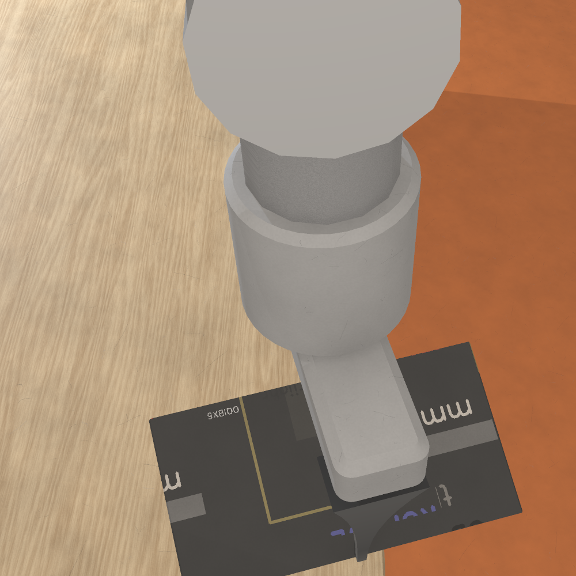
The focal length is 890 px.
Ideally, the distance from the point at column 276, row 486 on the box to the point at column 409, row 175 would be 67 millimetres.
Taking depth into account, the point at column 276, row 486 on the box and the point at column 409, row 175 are 205 millimetres apart.
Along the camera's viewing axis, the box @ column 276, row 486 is 433 millimetres out.
